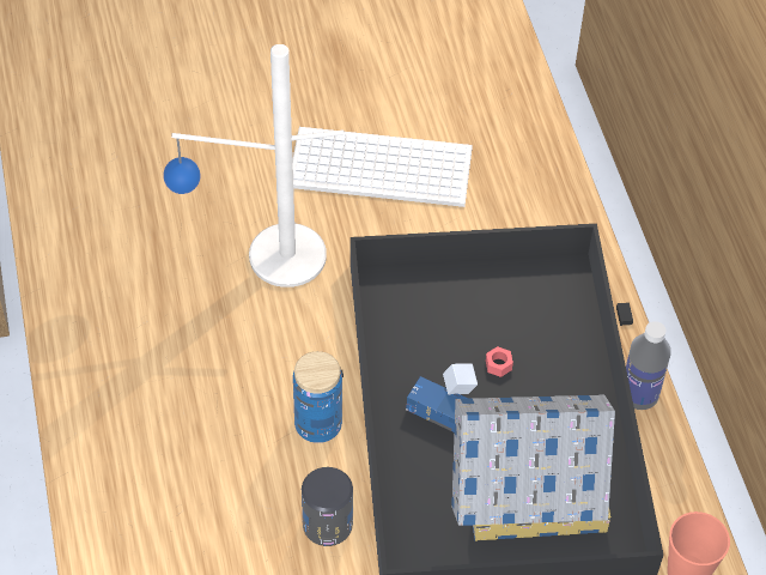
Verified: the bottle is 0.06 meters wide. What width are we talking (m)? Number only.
0.06
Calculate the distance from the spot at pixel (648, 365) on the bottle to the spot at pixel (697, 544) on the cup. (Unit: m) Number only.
0.28
